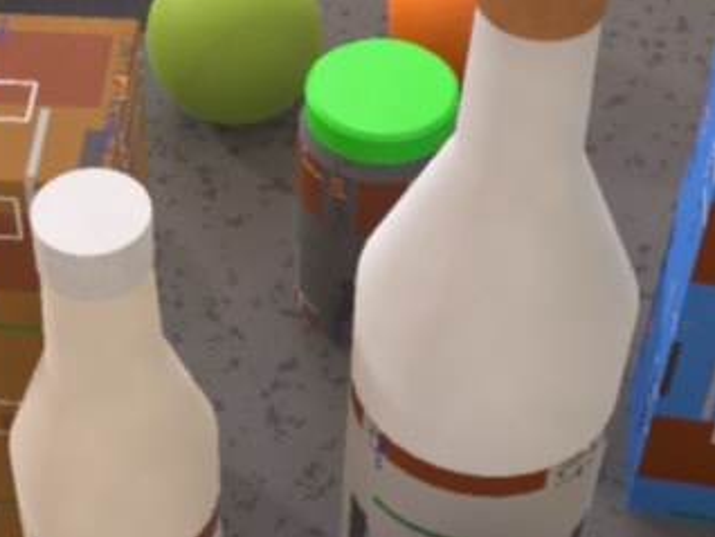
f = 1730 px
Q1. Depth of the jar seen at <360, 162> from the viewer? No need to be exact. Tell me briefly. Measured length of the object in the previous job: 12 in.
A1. Somewhere near 25 in.

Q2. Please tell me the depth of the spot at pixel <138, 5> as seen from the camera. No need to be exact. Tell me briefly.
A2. Depth: 87 in.

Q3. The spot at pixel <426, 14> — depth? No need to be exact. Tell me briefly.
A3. 30 in, roughly.

